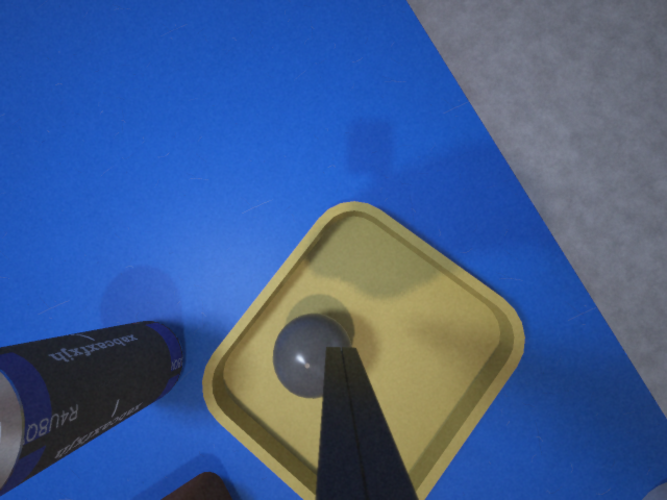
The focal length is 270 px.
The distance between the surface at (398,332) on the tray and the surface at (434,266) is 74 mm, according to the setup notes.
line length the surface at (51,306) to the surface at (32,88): 263 mm
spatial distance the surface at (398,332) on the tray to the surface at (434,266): 74 mm
